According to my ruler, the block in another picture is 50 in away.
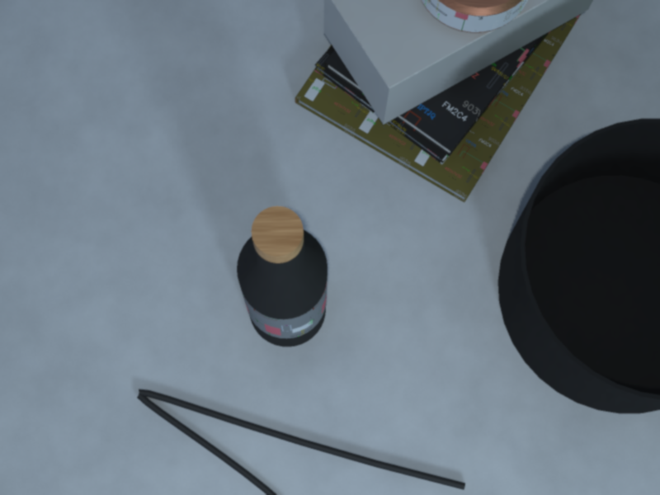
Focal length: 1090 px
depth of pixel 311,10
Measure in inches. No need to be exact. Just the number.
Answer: 36
